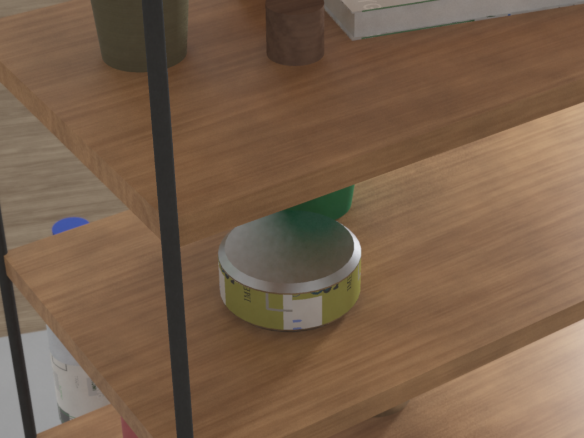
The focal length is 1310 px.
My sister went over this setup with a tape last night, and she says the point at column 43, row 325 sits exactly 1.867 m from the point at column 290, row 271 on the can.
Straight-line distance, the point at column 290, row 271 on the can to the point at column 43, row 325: 1.867 m.
